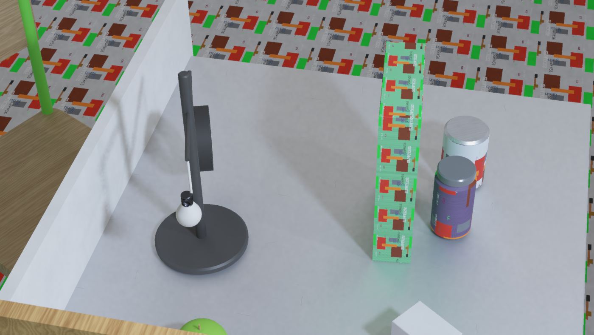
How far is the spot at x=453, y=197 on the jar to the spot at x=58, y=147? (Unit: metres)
1.27 m.
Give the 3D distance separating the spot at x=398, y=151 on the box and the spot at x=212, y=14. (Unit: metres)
2.41 m.
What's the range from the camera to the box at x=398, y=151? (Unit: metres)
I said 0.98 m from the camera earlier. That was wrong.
1.51 m.
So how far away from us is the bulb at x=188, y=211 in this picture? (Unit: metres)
1.49 m.
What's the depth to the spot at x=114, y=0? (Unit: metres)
3.9 m.
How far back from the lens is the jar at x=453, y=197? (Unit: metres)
1.63 m.
